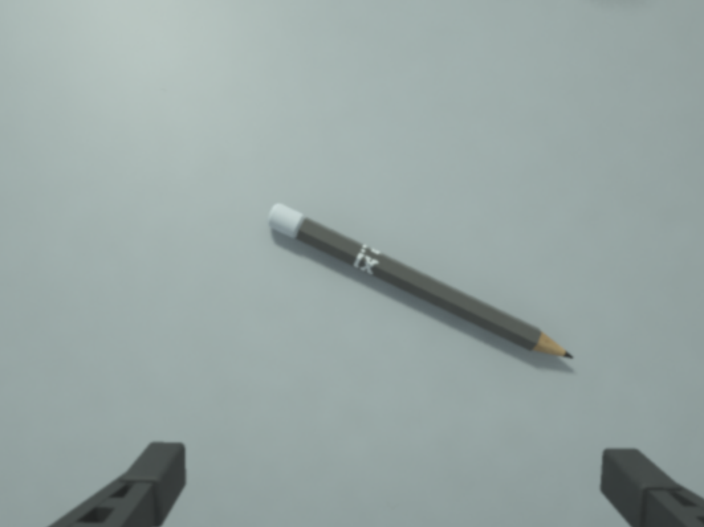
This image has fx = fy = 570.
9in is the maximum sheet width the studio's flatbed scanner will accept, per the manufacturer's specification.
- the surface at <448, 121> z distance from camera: 7.4in
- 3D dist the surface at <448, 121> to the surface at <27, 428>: 6.1in
